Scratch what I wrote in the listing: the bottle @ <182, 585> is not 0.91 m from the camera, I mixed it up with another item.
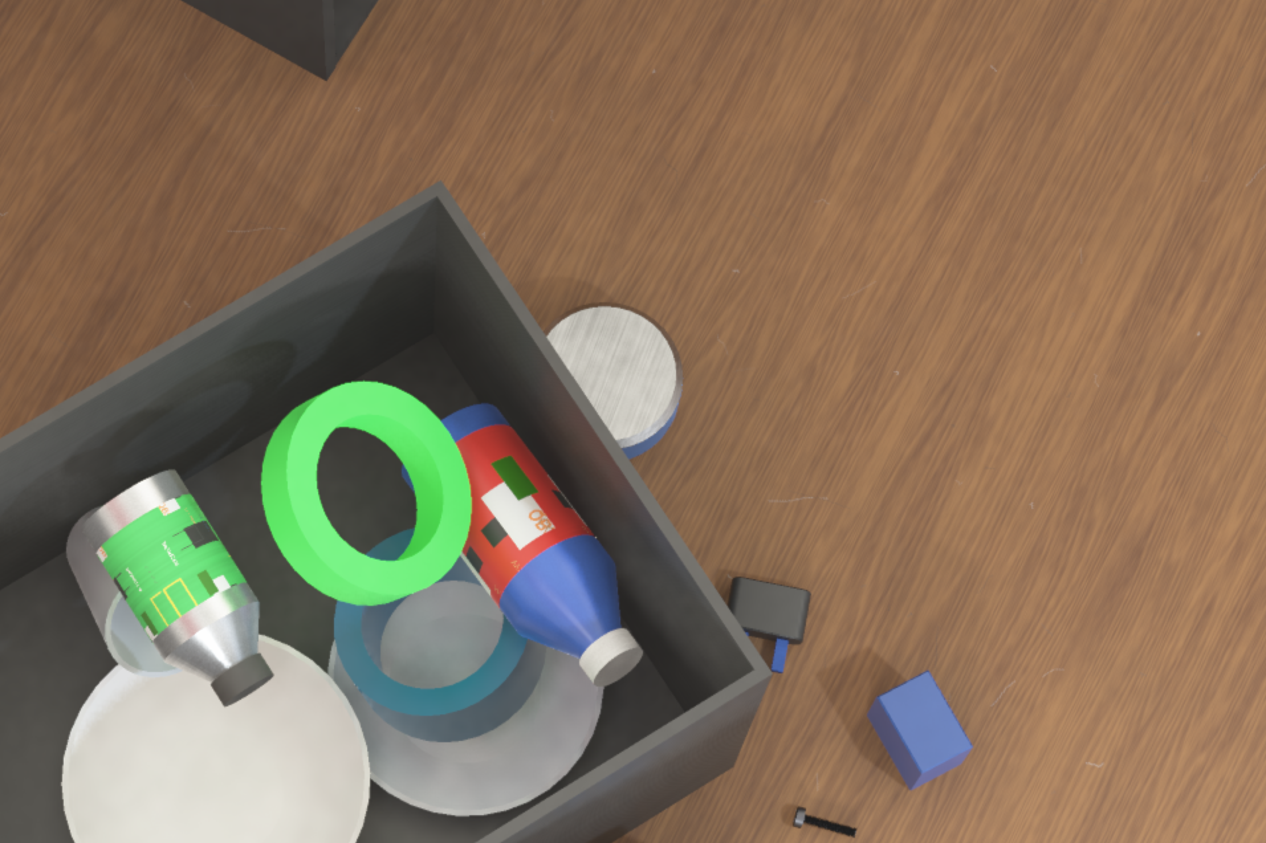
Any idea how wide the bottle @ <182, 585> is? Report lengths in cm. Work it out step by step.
Depth ≈ 184.8 cm
Endpoints: (139, 622), (233, 563)
Size in the image = √((233 - 139)² + (622 - 563)²) = 111 px
Focal length ≈ 3680 px
Real size = depth × size in the image / focal length = 184.8 × 111 / 3680 = 5.6 cm
